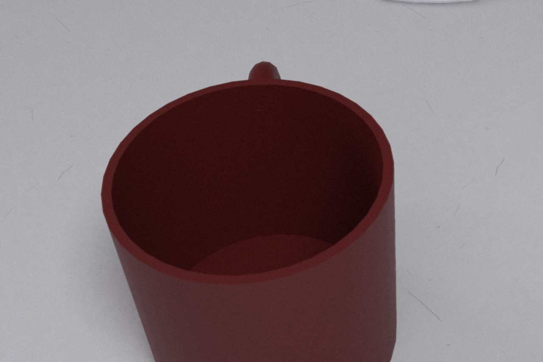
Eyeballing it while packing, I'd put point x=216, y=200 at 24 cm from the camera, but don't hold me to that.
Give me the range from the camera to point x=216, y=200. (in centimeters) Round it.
32
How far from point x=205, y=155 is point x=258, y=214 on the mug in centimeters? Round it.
4
